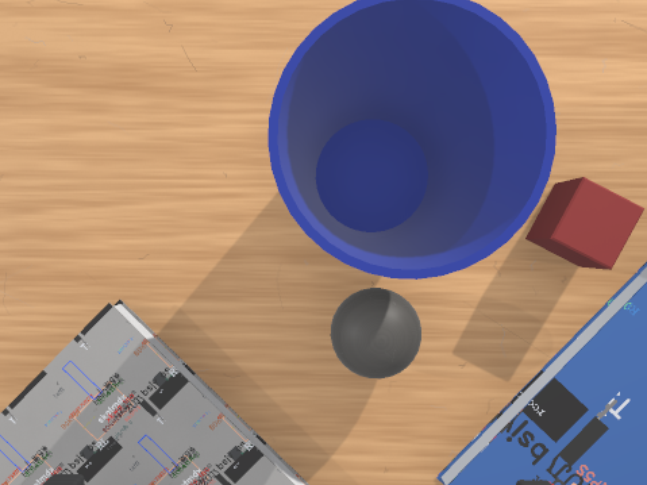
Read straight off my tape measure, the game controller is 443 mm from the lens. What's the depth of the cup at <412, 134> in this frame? ~281 mm
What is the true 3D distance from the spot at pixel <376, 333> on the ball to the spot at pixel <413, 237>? ~45 mm
